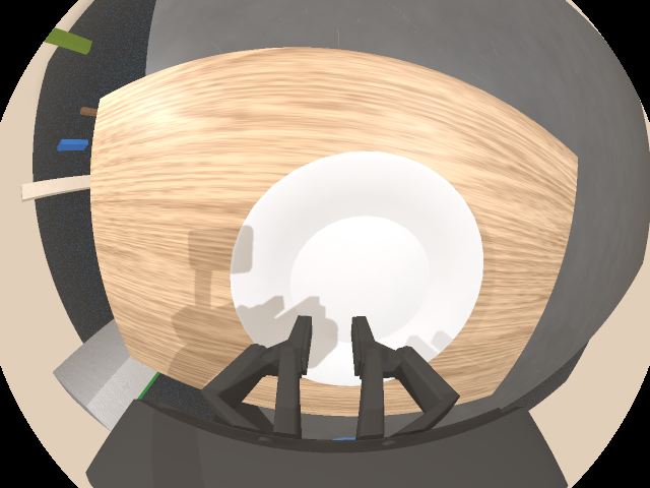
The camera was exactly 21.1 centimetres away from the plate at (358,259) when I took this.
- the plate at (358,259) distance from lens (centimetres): 21.1
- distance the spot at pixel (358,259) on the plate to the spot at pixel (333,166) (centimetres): 9.4
